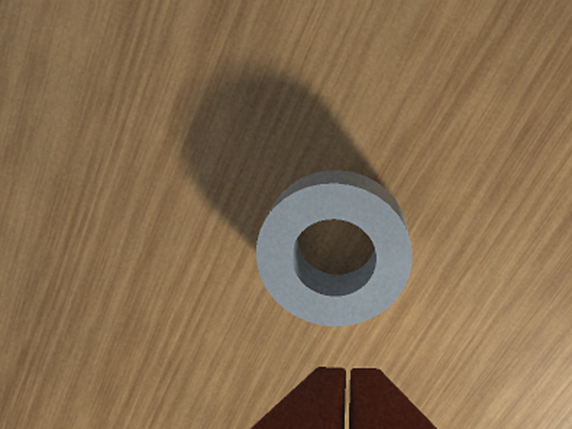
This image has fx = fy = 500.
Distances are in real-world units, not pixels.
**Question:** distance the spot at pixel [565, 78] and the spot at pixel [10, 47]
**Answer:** 7.9 inches

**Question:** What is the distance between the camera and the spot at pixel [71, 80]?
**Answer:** 7.9 inches

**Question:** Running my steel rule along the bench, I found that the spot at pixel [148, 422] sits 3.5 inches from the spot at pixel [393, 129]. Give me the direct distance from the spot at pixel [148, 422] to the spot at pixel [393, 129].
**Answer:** 3.5 inches

